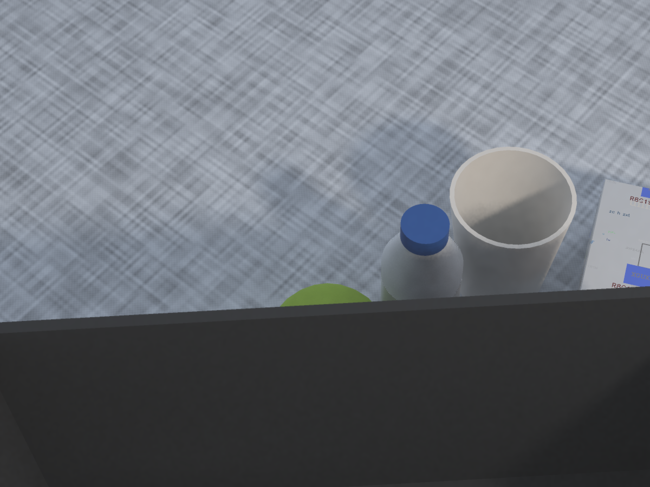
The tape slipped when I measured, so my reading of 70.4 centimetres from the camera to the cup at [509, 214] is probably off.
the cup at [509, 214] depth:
89.5 centimetres
